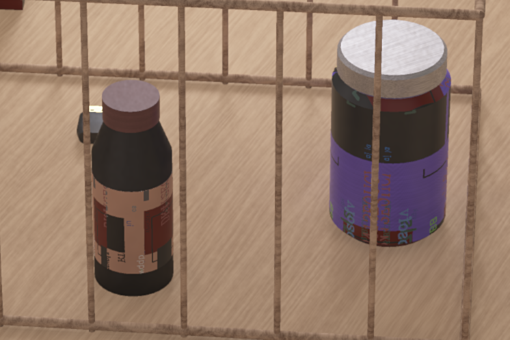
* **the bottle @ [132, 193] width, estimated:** 0.04 m
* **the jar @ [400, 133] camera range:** 1.8 m
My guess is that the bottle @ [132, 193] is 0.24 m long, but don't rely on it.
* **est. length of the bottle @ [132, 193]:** 0.12 m
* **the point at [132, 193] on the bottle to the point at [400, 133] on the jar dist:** 0.15 m
